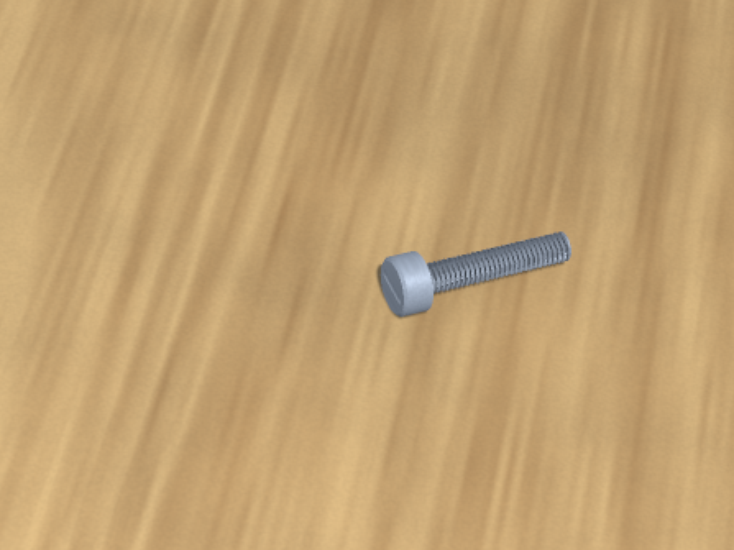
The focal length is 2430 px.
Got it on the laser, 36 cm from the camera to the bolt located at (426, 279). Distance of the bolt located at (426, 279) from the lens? 36 cm
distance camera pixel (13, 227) About 36.7 cm
